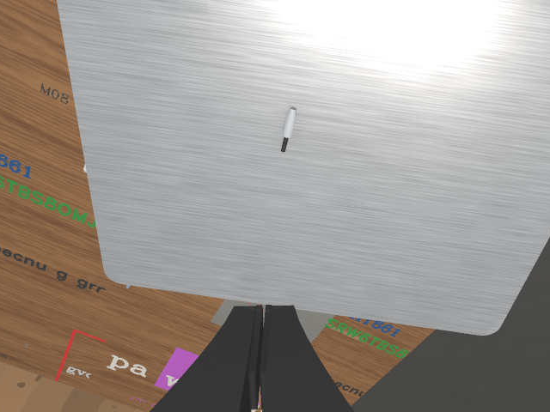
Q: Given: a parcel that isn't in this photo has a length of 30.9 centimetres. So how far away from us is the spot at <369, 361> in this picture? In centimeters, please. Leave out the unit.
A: 49.9
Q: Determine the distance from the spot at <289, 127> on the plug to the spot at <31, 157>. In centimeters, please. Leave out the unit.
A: 21.7
